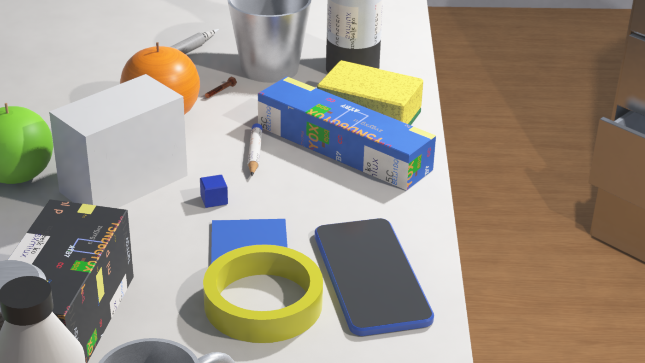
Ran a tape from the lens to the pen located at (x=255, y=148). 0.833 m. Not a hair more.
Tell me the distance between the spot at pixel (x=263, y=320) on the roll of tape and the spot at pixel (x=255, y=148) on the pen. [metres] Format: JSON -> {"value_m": 0.202}
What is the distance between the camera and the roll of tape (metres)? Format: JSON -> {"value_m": 0.661}
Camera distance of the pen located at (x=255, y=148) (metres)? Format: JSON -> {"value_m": 0.833}
